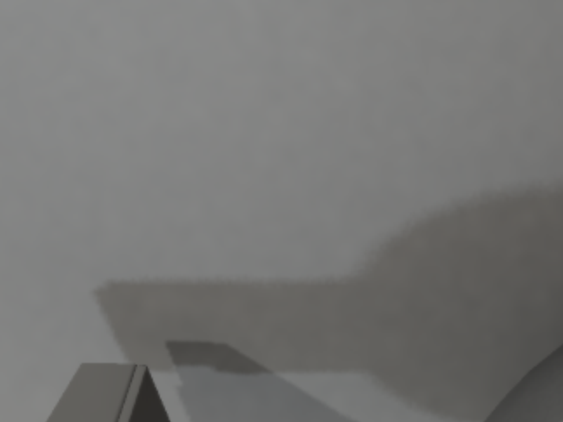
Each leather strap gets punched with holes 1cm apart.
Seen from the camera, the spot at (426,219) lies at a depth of 10cm.
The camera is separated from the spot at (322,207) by 10.2cm.
